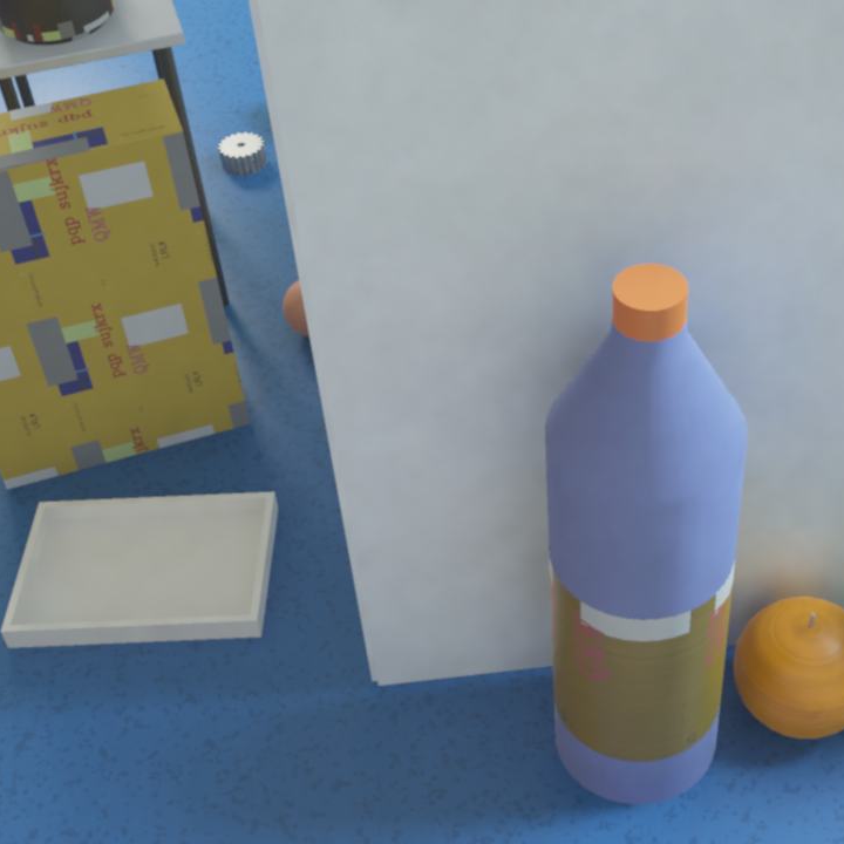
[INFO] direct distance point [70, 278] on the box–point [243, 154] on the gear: 361 millimetres
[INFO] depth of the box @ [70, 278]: 849 millimetres
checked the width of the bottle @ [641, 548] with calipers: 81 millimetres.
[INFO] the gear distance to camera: 1149 millimetres
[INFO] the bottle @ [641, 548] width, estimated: 81 millimetres
